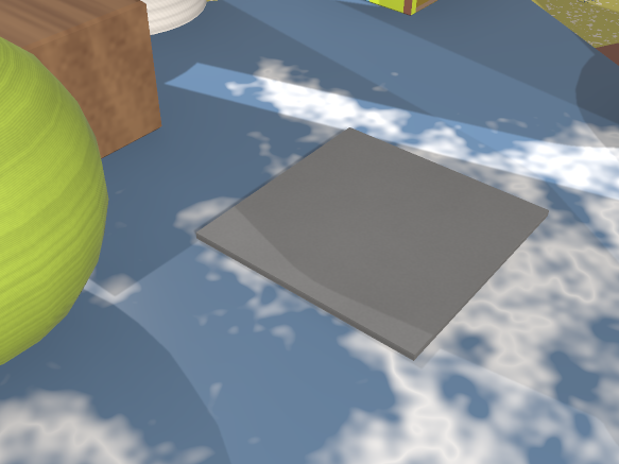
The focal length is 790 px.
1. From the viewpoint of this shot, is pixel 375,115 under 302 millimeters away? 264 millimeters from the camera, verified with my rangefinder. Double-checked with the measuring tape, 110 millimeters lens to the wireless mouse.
yes
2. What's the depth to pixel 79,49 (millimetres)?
218 millimeters.
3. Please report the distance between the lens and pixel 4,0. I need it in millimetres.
The camera is 228 millimeters from pixel 4,0.
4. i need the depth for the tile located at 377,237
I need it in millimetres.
211 millimeters.
